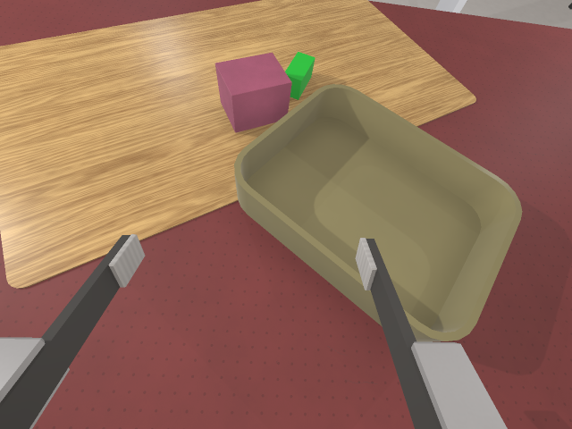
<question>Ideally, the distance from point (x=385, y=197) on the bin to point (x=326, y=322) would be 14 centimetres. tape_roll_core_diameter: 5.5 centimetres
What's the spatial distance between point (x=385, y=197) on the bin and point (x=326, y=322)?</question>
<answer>Measured point to point, point (x=385, y=197) on the bin and point (x=326, y=322) are 17.3 centimetres apart.</answer>
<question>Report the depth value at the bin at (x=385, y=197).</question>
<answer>The camera is separated from the bin at (x=385, y=197) by 34.1 centimetres.</answer>
